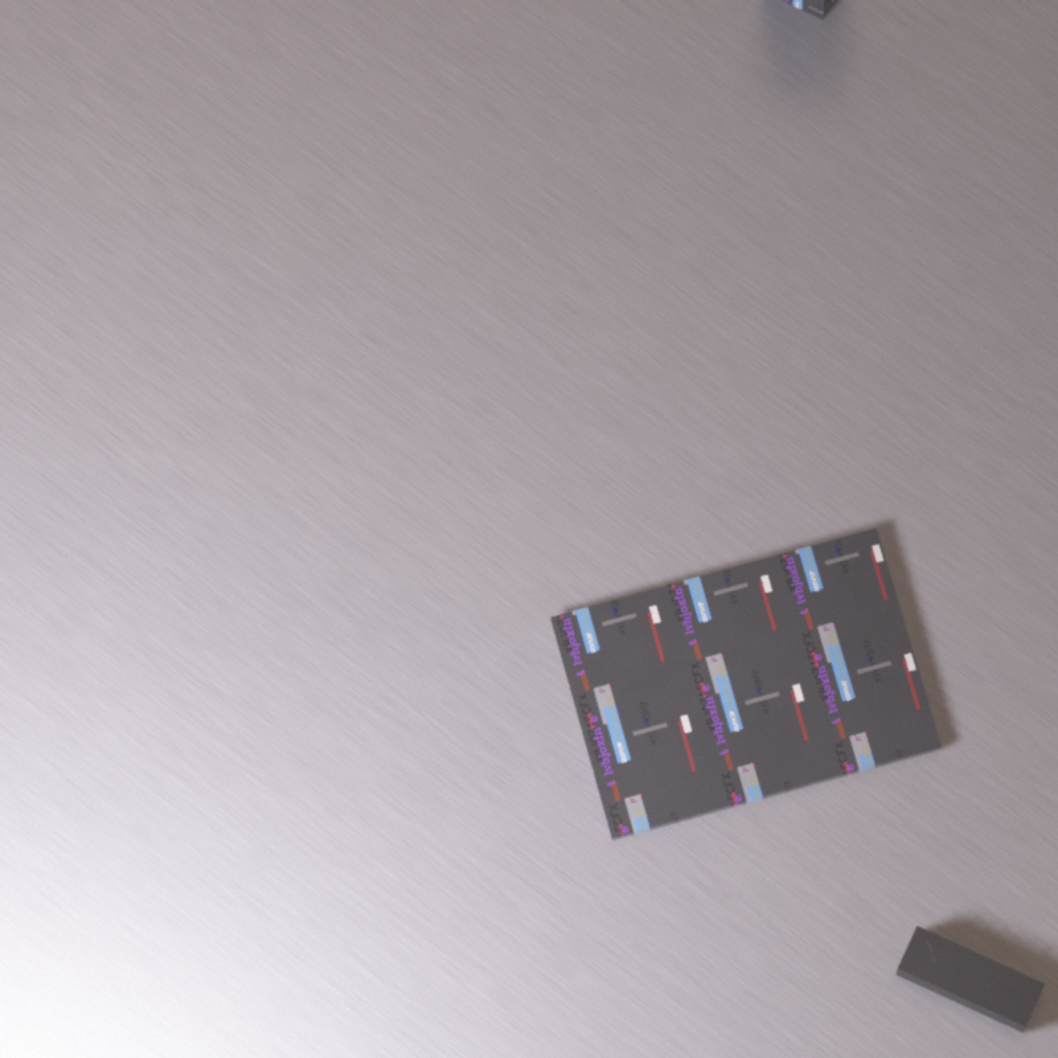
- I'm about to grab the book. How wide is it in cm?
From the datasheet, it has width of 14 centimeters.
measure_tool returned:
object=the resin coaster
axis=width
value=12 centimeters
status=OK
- 14 centimeters
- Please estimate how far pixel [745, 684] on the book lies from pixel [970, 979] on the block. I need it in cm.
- 22 centimeters
